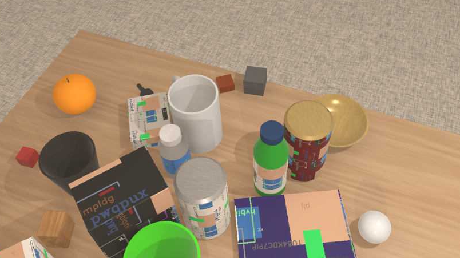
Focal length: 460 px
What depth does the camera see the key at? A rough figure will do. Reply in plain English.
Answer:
The range from the camera to the key is 82 centimetres.
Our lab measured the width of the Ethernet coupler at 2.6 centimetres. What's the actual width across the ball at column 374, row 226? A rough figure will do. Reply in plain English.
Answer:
Measured across, the ball at column 374, row 226 comes to 4 centimetres.
